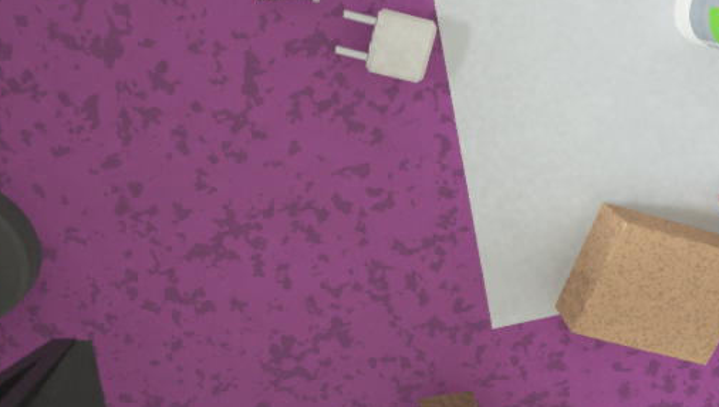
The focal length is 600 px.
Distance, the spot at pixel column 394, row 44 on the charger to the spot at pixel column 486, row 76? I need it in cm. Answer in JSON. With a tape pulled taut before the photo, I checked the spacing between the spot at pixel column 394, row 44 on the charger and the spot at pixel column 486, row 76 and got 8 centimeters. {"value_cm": 8}
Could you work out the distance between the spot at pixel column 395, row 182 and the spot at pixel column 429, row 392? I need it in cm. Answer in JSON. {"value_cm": 21.1}
